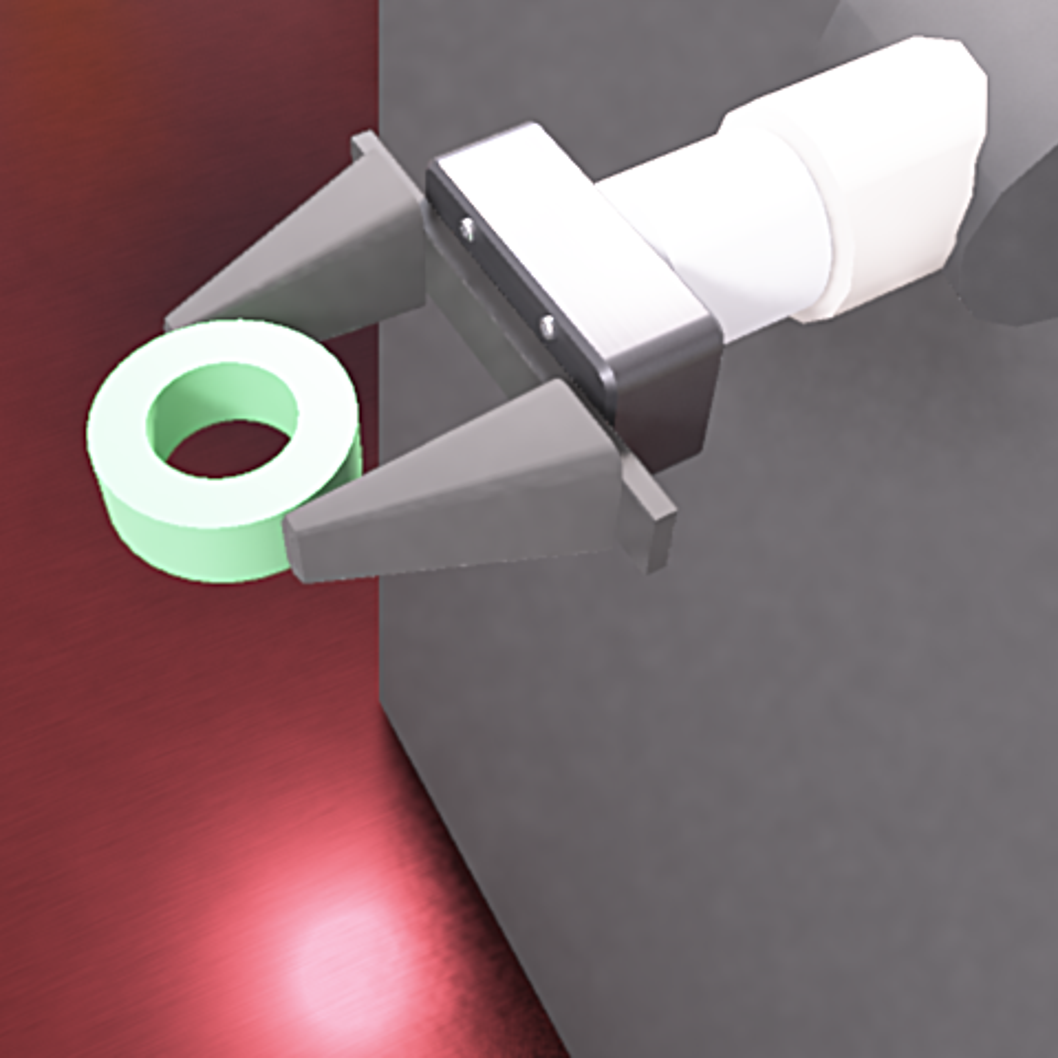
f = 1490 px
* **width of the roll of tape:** 53mm.
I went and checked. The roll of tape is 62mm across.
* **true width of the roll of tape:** 62mm.
